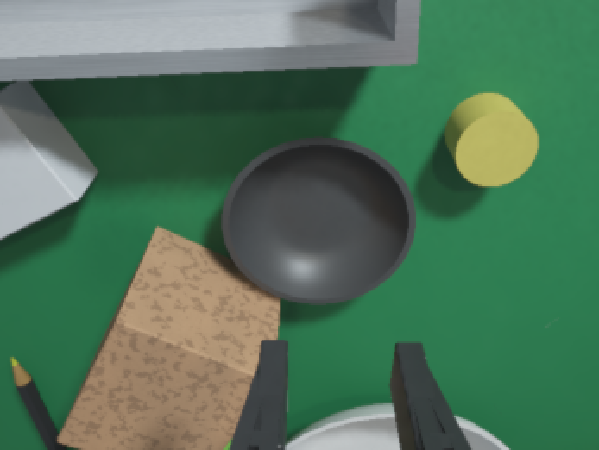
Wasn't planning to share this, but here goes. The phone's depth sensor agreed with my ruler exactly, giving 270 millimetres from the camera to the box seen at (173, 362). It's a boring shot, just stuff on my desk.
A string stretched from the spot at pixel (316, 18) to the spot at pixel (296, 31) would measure 26 millimetres.
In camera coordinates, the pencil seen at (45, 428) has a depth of 404 millimetres.
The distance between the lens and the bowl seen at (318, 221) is 321 millimetres.
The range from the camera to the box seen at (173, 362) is 270 millimetres.
